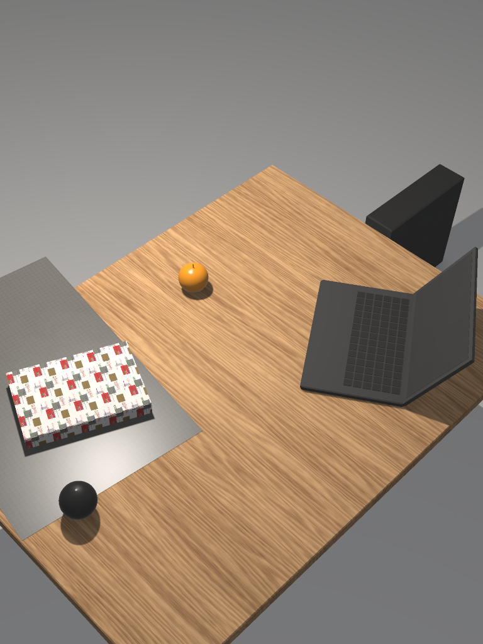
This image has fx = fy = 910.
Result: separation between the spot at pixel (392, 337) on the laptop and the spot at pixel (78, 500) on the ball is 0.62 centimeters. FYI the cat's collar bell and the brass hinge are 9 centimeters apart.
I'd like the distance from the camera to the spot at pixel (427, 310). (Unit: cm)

It's roughly 188 centimeters from the lens.

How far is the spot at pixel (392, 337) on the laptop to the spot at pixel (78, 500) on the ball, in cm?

0.62 centimeters can't be right. It looks like about 73 centimeters.

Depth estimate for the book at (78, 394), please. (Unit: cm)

Estimated at 174 centimeters.

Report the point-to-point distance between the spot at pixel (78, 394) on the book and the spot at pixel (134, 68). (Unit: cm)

roughly 271 centimeters

